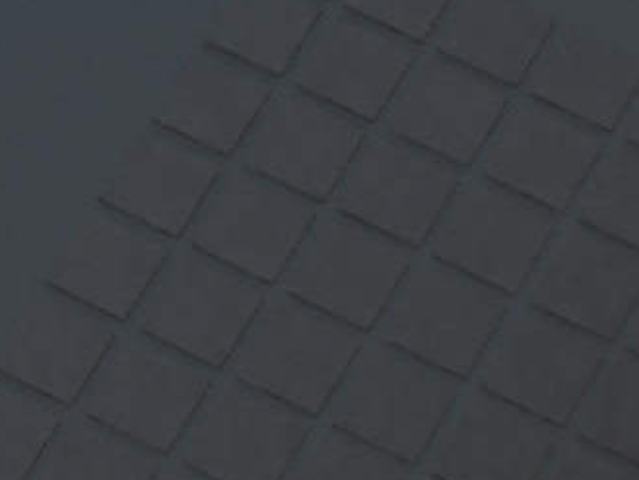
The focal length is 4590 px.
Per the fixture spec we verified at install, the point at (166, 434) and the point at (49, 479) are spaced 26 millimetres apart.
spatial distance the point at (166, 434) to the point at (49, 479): 26 millimetres
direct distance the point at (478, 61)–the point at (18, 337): 120 millimetres
